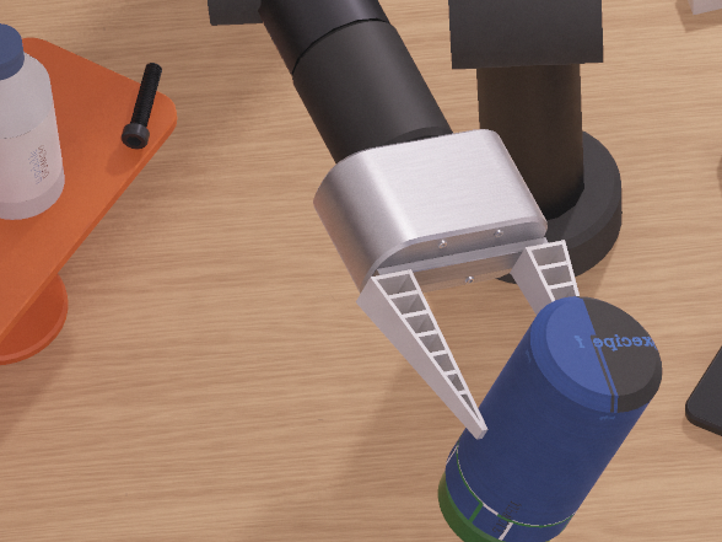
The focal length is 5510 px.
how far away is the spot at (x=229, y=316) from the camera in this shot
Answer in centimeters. 314 centimetres
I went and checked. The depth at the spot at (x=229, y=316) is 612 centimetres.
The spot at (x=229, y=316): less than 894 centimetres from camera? yes
